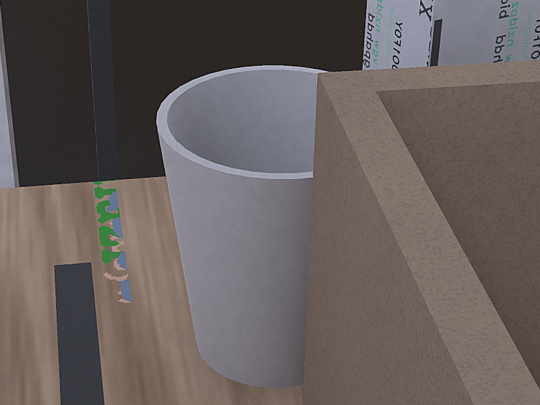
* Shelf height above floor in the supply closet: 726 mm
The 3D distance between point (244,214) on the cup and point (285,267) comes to 22 mm.
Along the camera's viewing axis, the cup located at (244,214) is 322 mm out.
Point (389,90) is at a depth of 271 mm.
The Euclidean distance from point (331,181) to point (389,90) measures 25 mm.
